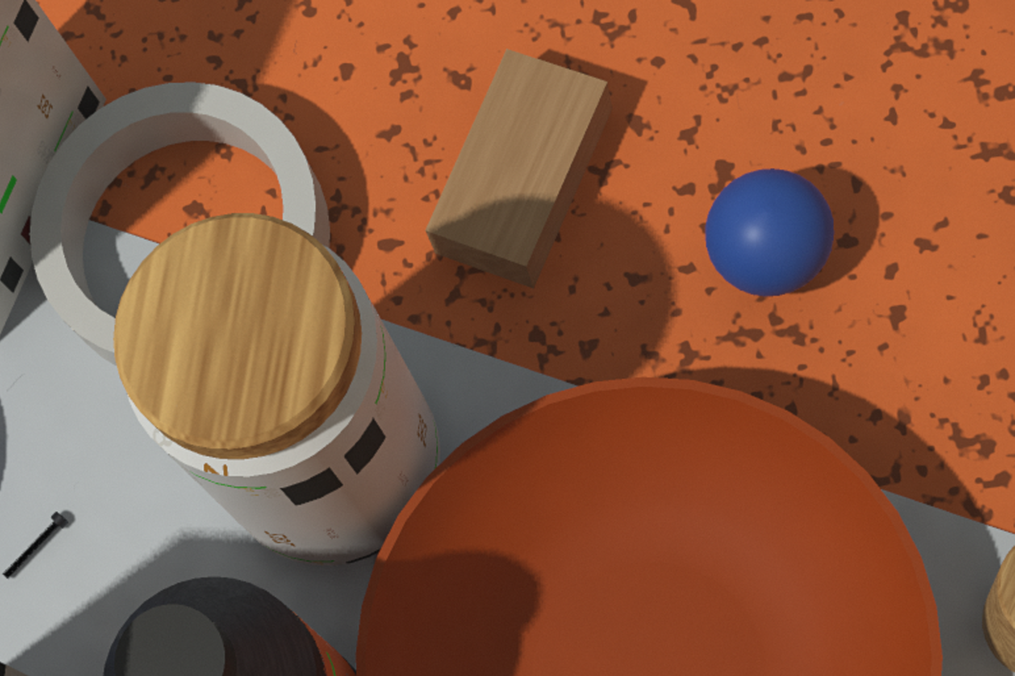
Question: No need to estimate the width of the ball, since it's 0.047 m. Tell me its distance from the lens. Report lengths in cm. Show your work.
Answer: Physical span ≈ 4.7 cm (given)
Edges: (705, 232), (832, 232)
Apparent span = 832 - 705 = 127 px
Focal length ≈ 2210 px
Distance = focal length · physical span / apparent span = 2210 · 4.7 / 127 = 81.8 cm
